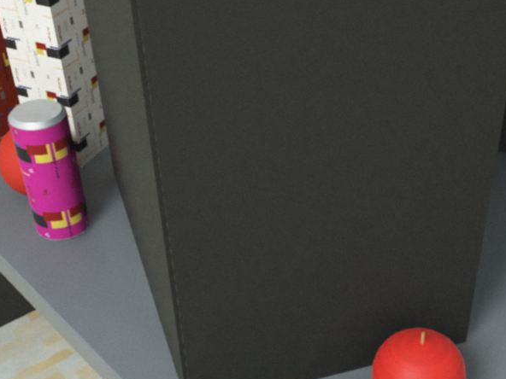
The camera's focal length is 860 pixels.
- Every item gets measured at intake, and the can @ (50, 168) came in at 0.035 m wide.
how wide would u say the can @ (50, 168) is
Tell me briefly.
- Measured across, the can @ (50, 168) comes to 0.035 m.
